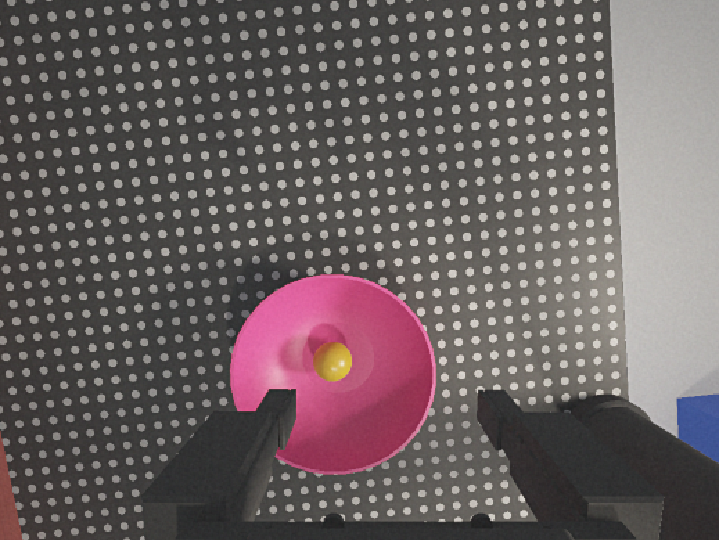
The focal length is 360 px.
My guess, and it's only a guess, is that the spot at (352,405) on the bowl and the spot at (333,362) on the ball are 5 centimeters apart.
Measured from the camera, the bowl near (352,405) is 38 centimeters away.
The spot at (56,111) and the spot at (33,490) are 42 centimeters apart.
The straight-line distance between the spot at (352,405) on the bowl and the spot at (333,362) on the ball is 7 centimeters.
